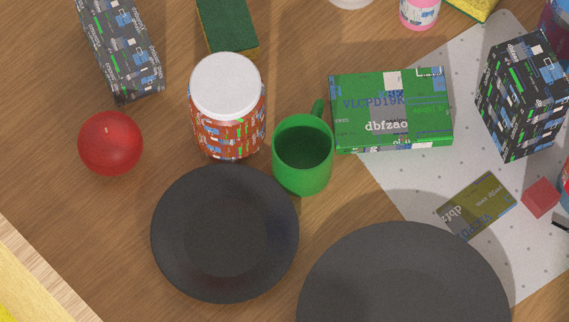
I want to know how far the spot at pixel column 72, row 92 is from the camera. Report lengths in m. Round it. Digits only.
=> 1.8
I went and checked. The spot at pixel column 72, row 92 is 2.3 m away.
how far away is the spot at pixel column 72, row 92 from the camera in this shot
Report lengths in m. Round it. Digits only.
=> 2.3
